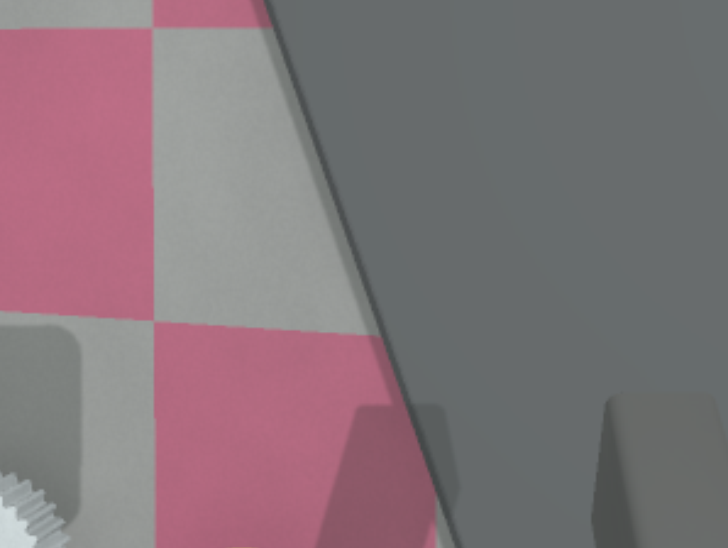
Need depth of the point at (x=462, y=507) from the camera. 200mm
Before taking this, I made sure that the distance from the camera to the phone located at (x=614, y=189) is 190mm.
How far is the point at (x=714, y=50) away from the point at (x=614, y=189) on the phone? 23mm
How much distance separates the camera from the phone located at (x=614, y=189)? 190mm
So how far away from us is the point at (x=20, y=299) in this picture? 229mm
